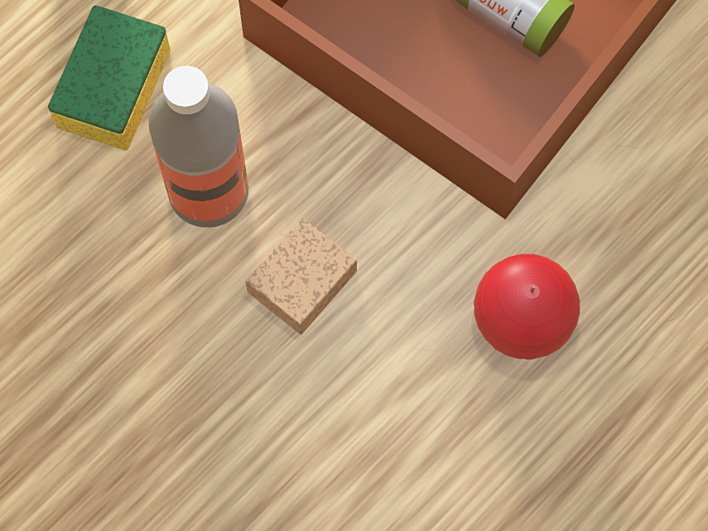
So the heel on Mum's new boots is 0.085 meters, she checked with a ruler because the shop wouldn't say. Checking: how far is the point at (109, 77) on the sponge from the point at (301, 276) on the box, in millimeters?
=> 219 millimeters.
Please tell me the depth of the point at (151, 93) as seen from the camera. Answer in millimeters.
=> 1273 millimeters.
